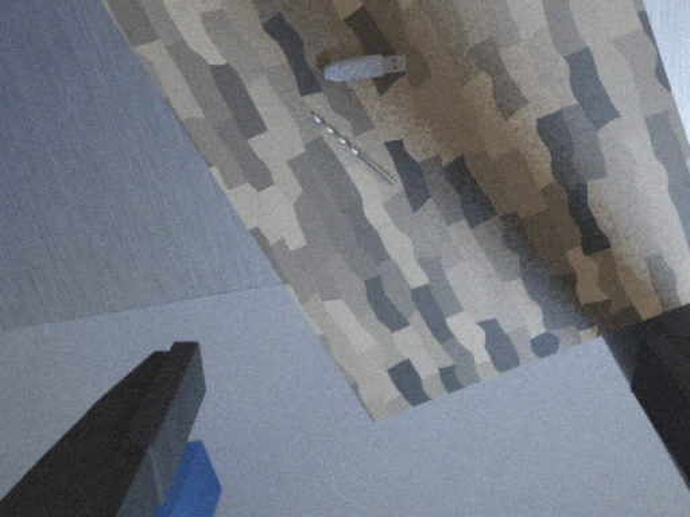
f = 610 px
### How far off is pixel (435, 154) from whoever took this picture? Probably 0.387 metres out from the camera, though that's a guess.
0.346 metres.

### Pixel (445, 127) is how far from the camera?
0.339 metres.

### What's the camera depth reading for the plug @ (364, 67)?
0.318 metres.

